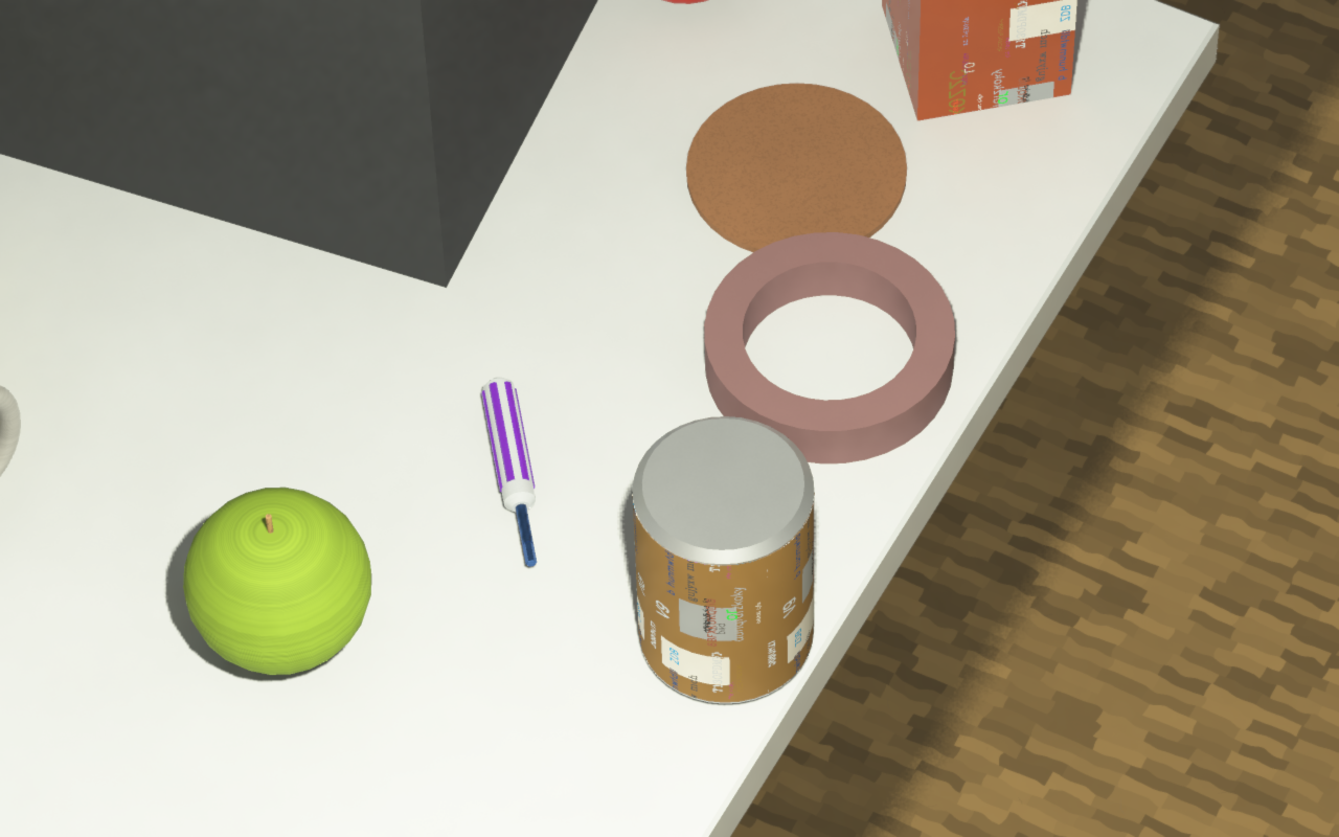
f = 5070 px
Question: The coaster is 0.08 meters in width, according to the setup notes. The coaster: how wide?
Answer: It's 0.08 meters.

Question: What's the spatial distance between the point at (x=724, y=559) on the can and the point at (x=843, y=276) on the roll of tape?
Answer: Straight line: 0.19 meters.

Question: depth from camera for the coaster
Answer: That's 1.84 meters.

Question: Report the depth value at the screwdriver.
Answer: The camera is 1.75 meters from the screwdriver.

